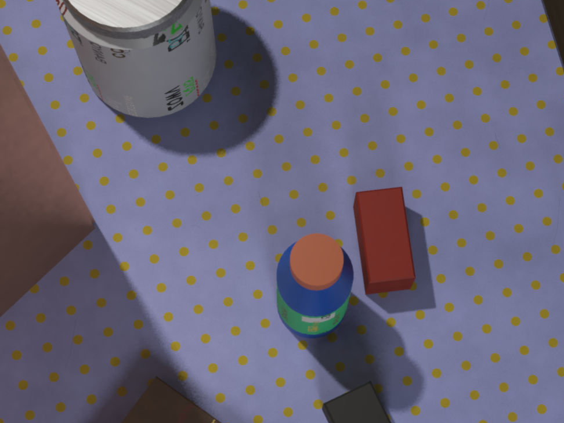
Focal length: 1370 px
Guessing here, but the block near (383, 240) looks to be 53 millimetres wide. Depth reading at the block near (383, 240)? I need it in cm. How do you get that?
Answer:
Physical size ≈ 3.3 cm
Edge pixels: (358, 244), (409, 236)
Size in the image = √((409 - 358)² + (244 - 236)²) = 52 px
Depth = focal length · physical size / size in the image = 1370 · 3.3 / 52 = 86.9 cm
